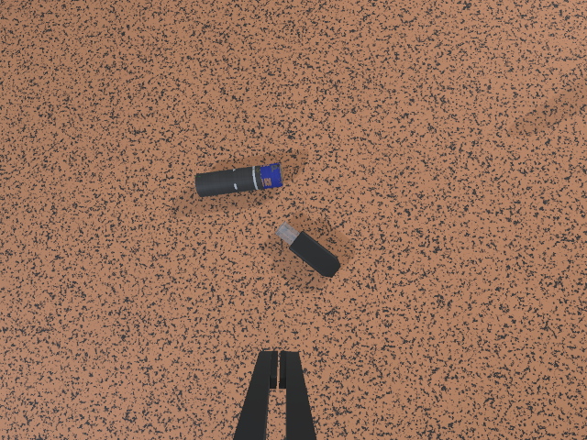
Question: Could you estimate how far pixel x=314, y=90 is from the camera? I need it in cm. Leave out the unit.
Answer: 25.4

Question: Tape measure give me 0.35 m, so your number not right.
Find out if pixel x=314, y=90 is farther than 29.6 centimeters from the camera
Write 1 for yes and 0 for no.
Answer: 1

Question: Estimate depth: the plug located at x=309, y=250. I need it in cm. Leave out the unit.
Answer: 31.1

